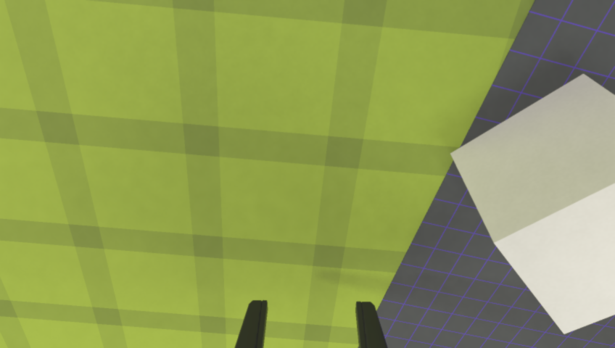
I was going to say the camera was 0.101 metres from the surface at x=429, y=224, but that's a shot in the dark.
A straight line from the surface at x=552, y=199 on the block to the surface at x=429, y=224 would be 0.047 metres long.
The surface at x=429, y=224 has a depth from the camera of 0.127 metres.
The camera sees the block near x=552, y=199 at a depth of 0.083 metres.
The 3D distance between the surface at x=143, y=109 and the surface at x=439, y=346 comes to 0.129 metres.
